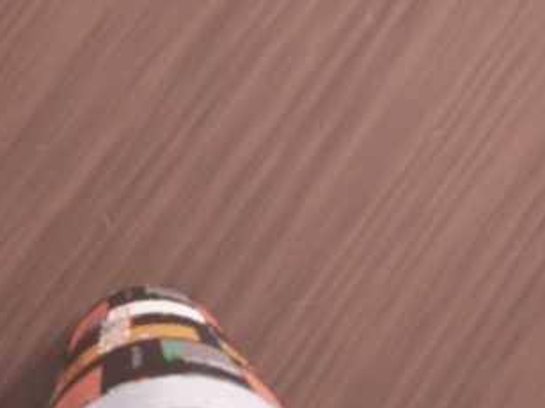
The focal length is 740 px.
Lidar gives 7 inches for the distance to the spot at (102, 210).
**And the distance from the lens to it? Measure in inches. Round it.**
Relative to the camera, the spot at (102, 210) sits at a depth of 7 inches.

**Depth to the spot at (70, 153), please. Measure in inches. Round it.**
The z-distance from the camera to the spot at (70, 153) is 7 inches.

